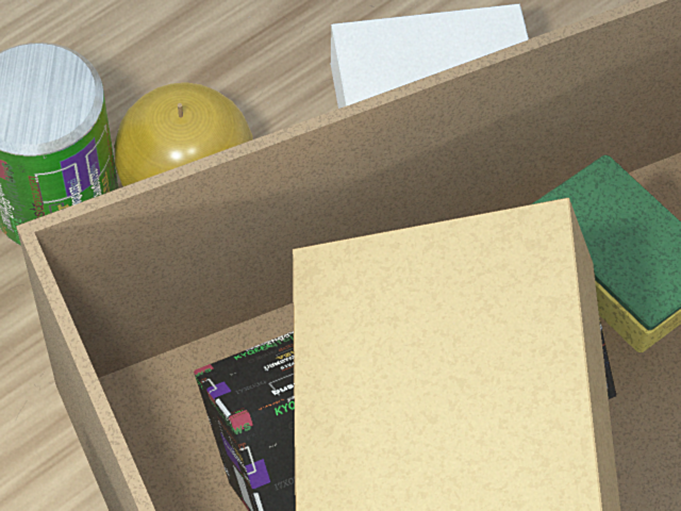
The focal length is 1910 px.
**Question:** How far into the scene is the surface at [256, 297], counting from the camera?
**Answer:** 1.059 m.

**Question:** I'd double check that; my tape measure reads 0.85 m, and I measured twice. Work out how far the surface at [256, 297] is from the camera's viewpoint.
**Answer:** 0.85 m.

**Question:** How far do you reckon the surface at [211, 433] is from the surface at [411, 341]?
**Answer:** 0.139 m.

